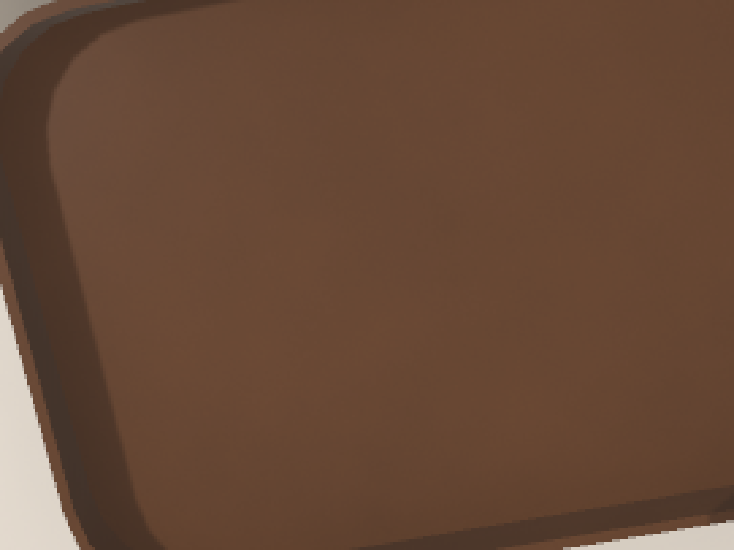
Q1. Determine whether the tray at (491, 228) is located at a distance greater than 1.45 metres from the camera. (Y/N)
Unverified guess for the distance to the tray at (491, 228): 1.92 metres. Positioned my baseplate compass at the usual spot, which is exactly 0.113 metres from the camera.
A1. N

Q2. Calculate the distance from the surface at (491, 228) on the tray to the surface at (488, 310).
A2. 0.017 metres

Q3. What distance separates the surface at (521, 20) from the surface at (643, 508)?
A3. 0.107 metres

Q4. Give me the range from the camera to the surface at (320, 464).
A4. 0.24 metres

